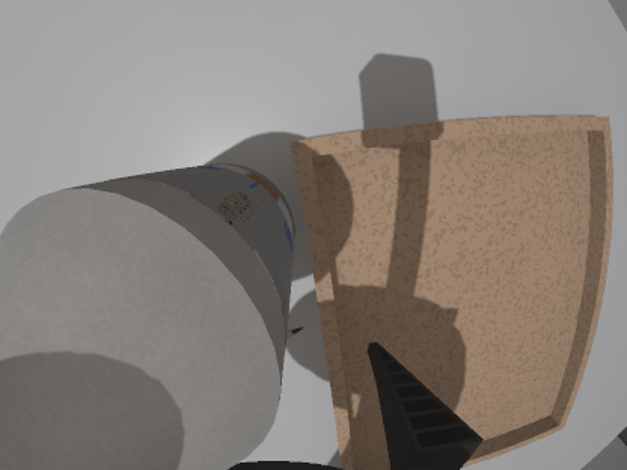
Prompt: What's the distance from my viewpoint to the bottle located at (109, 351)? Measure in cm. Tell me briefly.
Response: Approximately 3.2 cm.

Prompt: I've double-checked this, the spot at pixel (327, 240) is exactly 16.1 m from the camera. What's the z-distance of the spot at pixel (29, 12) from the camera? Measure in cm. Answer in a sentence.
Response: The spot at pixel (29, 12) sits about 12.2 cm away.

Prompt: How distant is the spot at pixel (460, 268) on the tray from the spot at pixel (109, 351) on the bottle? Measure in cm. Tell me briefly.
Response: Close to 17 cm.

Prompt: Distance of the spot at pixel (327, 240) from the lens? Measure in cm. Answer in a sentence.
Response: I think there's been a mix-up: it looks like 16.1 cm, not 16.1 m.

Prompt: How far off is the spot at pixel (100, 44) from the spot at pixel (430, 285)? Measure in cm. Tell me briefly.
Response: approx 22.2 cm

